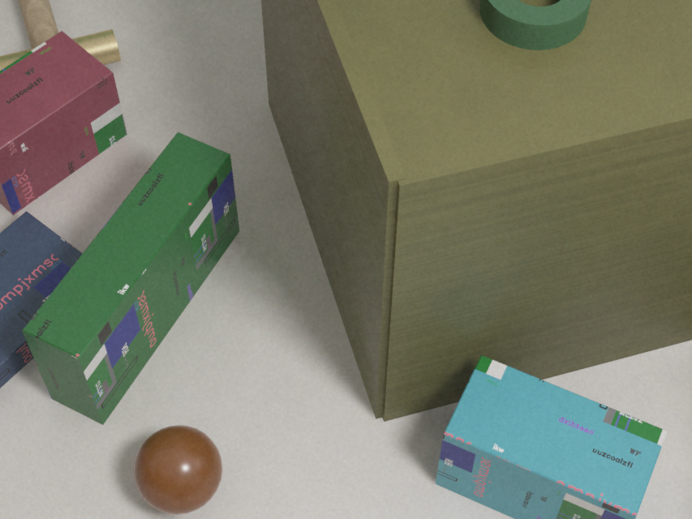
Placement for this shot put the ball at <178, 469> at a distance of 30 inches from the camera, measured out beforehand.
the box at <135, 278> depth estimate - 31.2 inches
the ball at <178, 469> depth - 30 inches
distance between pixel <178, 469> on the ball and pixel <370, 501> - 5.3 inches
